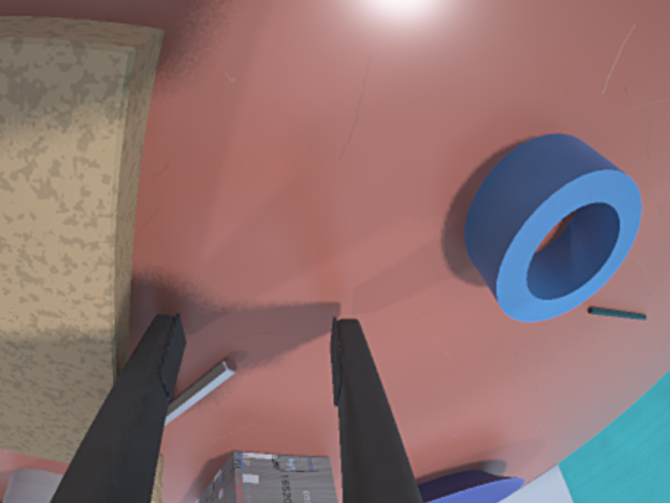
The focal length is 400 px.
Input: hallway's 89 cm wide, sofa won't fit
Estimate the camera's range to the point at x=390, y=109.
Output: 7.9 cm
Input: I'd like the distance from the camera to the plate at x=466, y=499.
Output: 29.4 cm
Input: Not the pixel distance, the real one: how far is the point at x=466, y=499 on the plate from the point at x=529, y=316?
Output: 28.4 cm
